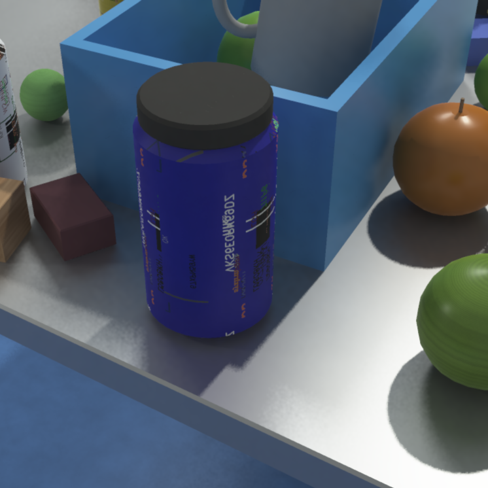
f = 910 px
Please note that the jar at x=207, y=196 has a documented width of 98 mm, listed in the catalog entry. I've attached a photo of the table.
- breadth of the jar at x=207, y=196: 98 mm
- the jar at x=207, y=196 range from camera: 615 mm
